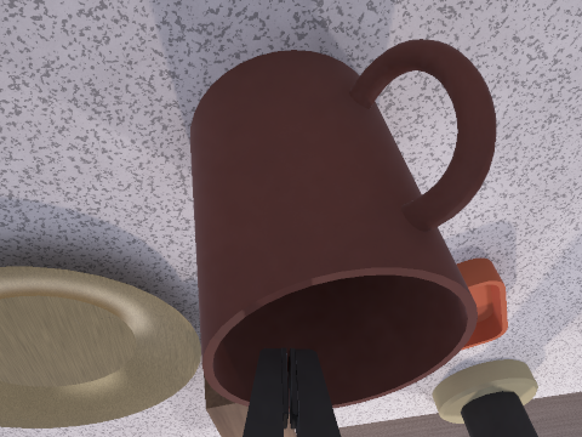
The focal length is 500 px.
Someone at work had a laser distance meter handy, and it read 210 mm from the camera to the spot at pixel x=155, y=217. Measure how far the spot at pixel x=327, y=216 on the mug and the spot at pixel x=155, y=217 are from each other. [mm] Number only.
116
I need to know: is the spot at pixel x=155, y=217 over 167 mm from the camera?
Yes
